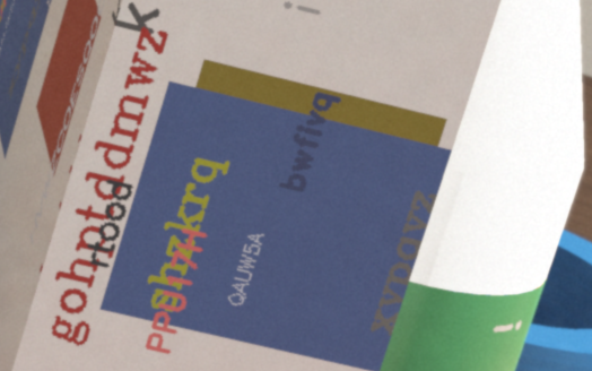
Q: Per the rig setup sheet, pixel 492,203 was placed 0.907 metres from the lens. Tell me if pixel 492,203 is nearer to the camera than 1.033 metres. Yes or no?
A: yes
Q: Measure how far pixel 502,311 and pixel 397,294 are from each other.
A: 0.166 metres
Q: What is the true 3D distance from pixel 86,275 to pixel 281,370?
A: 0.043 metres
